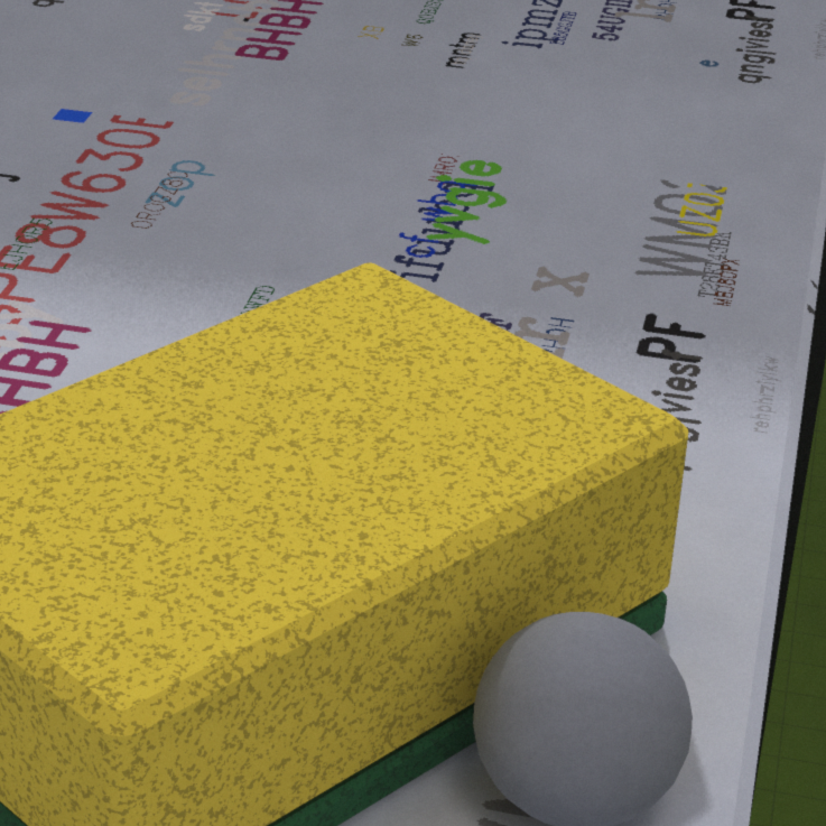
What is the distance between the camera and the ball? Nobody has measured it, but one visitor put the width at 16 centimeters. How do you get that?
Physical size ≈ 2.6 cm
Endpoints: (487, 768), (678, 672)
Size in pixels = √((678 − 487)² + (768 − 672)²) = 214 px
Focal length ≈ 2160 px
Depth = focal length × physical size ÷ size in pixels = 2160 × 2.6 ÷ 214 = 26.2 cm
